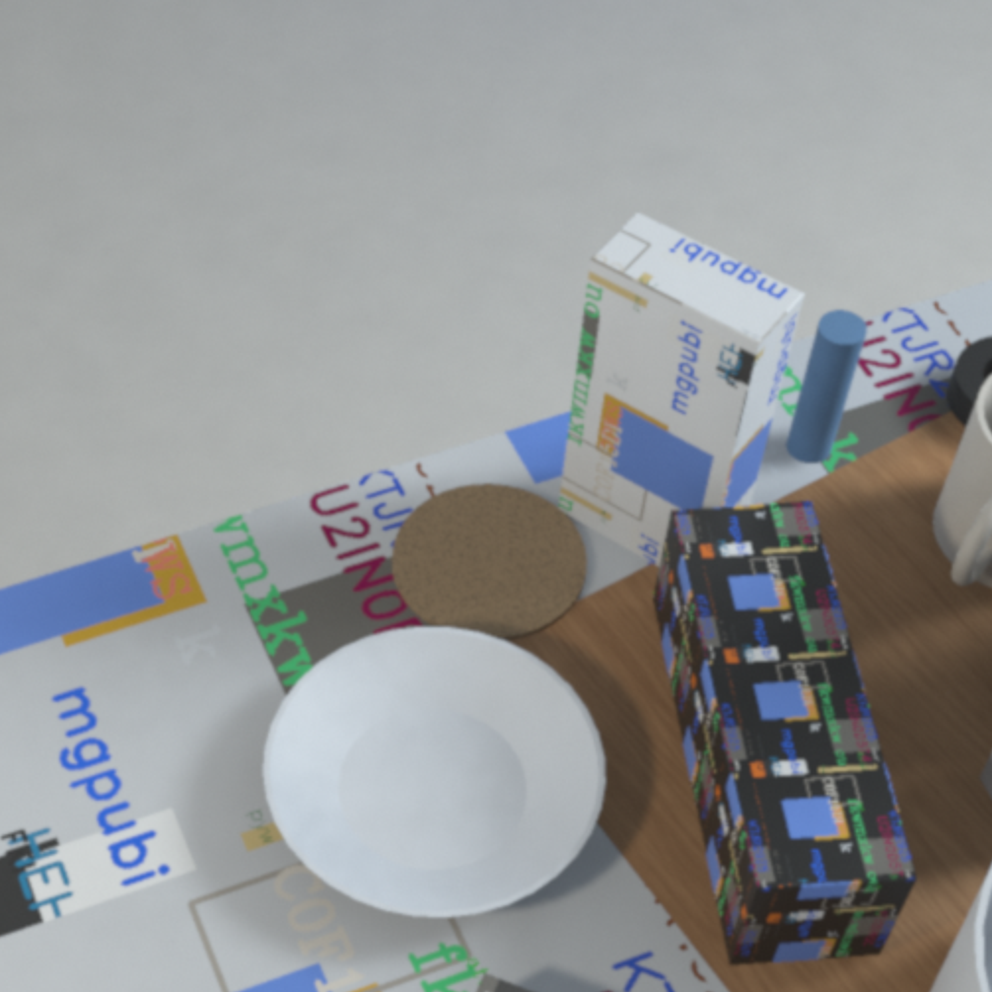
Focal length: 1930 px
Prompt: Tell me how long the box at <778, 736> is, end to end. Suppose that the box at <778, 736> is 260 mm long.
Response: 260 mm

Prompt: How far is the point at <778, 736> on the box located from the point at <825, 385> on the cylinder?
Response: 272 mm

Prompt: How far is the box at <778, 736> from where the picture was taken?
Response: 1018 mm

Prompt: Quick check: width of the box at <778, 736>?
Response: 103 mm

